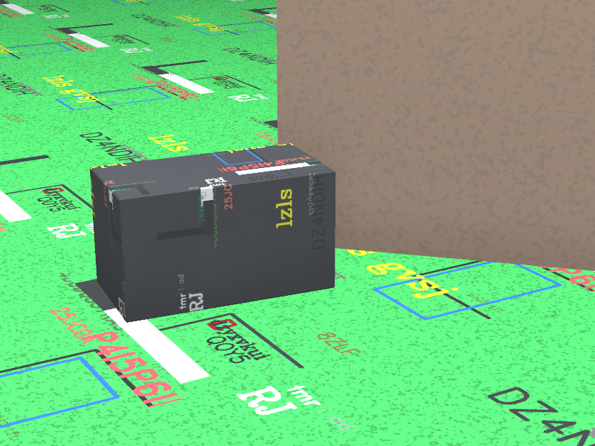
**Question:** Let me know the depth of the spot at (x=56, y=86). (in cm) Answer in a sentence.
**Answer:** Relative to the camera, the spot at (x=56, y=86) sits at a depth of 120.1 cm.

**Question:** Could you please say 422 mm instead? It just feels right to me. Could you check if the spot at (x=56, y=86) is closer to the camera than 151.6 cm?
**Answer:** Yep

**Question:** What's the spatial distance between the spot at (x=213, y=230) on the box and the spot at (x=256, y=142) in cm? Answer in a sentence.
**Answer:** Taking depth into account, the spot at (x=213, y=230) on the box and the spot at (x=256, y=142) are 35.3 cm apart.

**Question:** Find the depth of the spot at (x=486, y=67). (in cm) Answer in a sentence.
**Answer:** The spot at (x=486, y=67) is at a depth of 69.6 cm.

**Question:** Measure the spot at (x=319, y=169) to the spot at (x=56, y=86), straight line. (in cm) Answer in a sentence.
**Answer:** Between the spot at (x=319, y=169) and the spot at (x=56, y=86), the distance is 59.6 cm.

